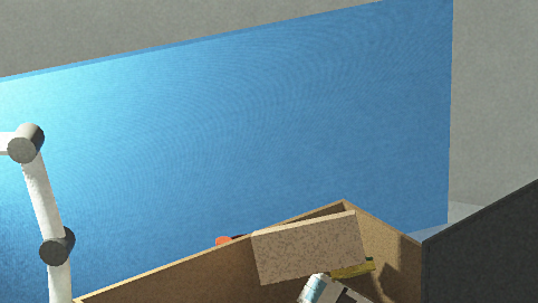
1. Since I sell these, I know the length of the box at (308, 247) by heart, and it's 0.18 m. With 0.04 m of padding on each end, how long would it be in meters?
0.26 m
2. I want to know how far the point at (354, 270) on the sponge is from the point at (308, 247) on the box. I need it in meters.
About 0.17 m
